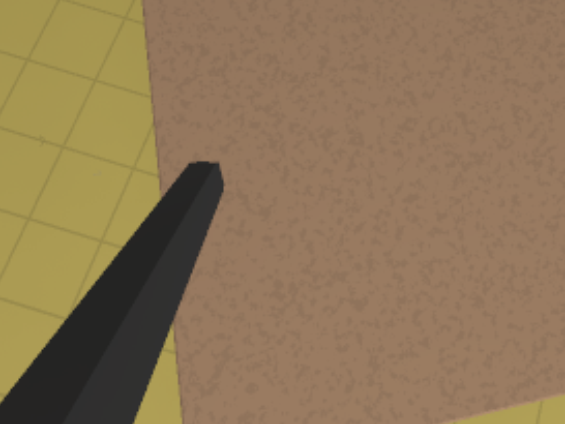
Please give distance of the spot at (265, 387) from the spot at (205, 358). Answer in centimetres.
around 1.8 centimetres
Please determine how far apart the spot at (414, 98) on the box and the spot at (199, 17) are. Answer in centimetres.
around 7.1 centimetres
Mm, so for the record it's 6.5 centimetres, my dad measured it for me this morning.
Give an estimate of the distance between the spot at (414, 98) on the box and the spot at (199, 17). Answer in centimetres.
6.5 centimetres
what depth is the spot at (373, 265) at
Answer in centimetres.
around 14.9 centimetres
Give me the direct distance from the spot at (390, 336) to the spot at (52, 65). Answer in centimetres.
around 17.2 centimetres
